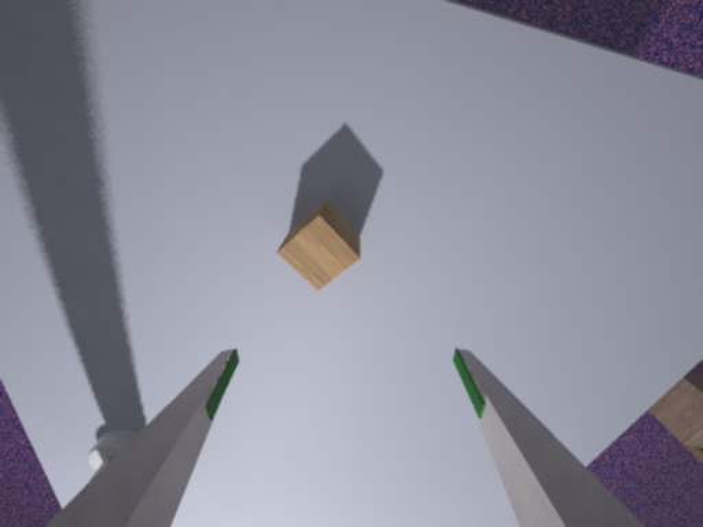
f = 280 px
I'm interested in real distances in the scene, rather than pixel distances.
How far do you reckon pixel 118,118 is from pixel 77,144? Straight-line distance, pixel 118,118 to pixel 77,144: 41 millimeters.
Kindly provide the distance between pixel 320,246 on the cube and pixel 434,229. As the crow flies, pixel 320,246 on the cube to pixel 434,229 is 98 millimeters.
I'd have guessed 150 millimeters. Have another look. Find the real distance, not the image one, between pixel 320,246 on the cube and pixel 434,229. A straight line from pixel 320,246 on the cube to pixel 434,229 would be 98 millimeters long.
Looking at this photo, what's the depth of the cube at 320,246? Relative to the camera, the cube at 320,246 sits at a depth of 193 millimeters.
